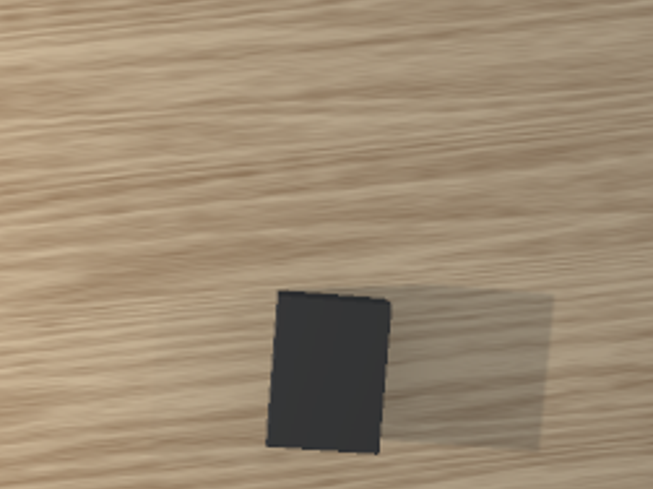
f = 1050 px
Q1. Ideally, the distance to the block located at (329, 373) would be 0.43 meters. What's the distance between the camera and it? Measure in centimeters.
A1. 41.6

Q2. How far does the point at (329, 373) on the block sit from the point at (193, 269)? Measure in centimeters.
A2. 7.5

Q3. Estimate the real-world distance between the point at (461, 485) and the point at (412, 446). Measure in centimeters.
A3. 2.8

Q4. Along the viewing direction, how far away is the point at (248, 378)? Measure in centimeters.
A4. 44.4

